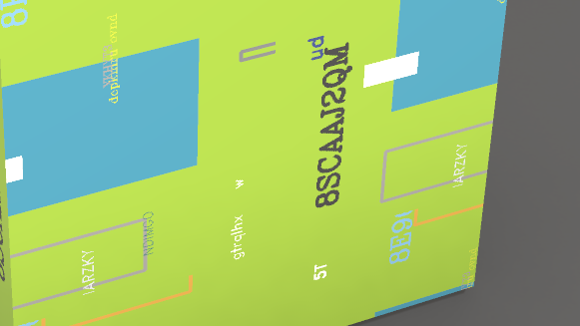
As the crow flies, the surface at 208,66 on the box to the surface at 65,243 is 32 millimeters.
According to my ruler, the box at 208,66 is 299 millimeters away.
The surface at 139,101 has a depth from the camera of 297 millimeters.
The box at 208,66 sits 299 millimeters from the camera.
